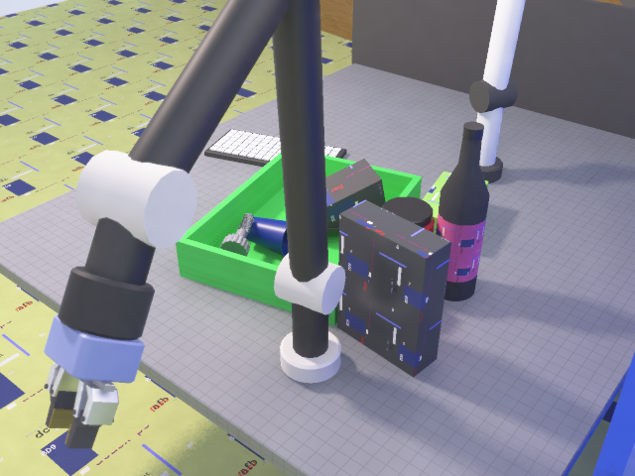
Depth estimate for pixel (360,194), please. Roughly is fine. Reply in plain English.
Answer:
I'd say 126 cm.
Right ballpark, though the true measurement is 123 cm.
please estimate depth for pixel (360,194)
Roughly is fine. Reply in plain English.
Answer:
According to the information above, 123 cm.
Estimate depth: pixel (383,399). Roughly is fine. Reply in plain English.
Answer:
96 cm.
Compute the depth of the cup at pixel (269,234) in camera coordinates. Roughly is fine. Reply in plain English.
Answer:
121 cm from the camera.
